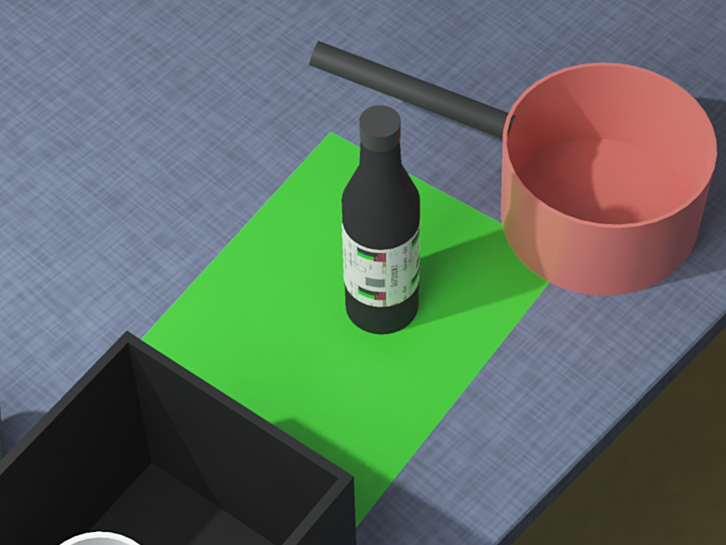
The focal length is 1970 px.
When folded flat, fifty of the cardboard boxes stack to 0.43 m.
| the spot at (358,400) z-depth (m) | 1.55 |
